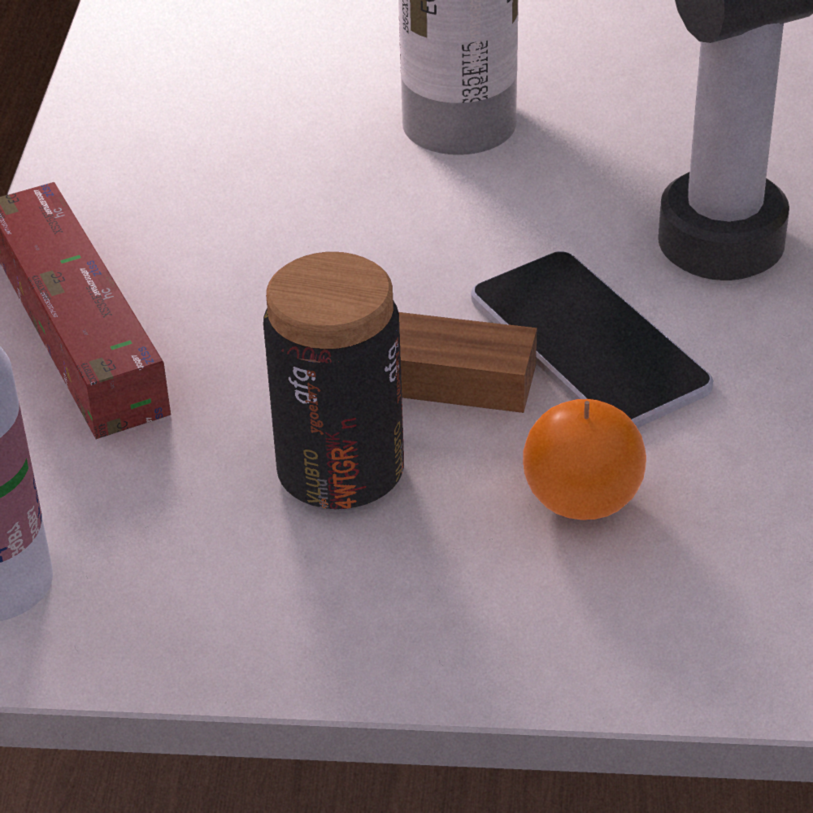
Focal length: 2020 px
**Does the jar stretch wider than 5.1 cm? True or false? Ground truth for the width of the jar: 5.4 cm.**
true

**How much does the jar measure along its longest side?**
10.9 cm

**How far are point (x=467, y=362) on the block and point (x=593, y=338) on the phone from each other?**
6.9 cm

